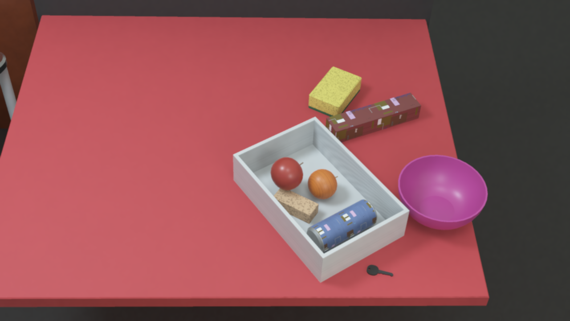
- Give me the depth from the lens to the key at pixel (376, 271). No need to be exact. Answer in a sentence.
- Measured from the camera, the key at pixel (376, 271) is 1.5 m away.
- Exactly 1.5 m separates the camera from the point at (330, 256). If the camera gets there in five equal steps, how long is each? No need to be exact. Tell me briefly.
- That would be 0.3 m.
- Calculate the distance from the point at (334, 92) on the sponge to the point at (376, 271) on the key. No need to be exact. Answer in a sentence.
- The point at (334, 92) on the sponge and the point at (376, 271) on the key are 0.5 m apart.
